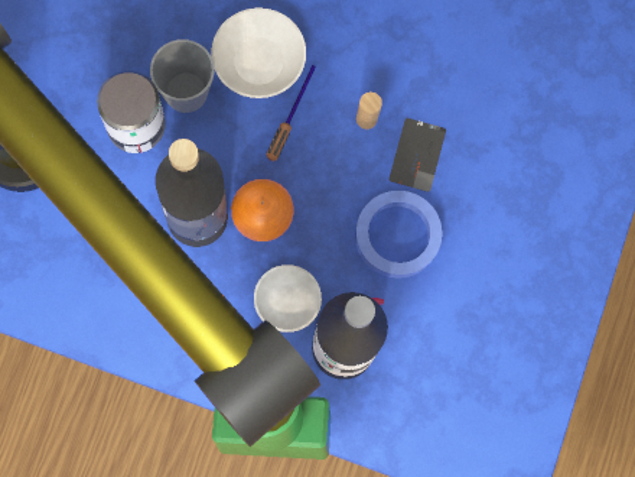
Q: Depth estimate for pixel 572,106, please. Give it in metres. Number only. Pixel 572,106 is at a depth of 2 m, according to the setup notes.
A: 2
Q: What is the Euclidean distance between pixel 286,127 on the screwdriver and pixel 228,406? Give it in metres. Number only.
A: 0.63
